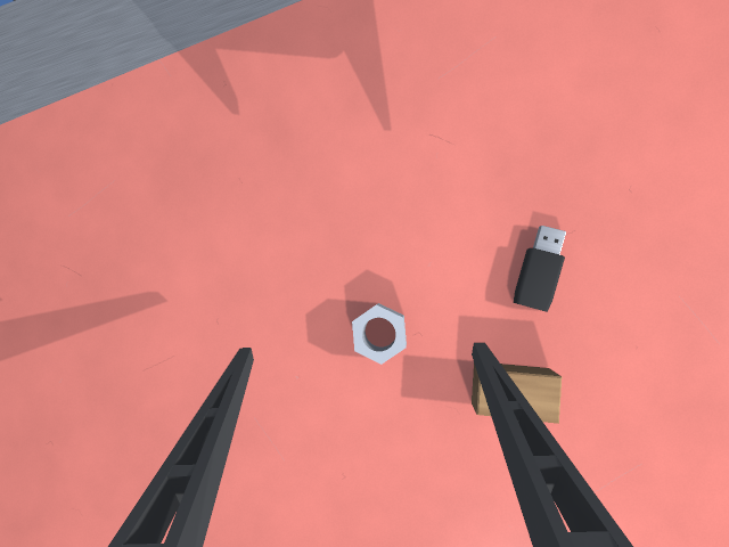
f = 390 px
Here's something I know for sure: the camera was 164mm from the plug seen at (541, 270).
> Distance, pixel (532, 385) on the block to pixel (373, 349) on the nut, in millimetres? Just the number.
65
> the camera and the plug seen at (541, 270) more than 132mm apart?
yes
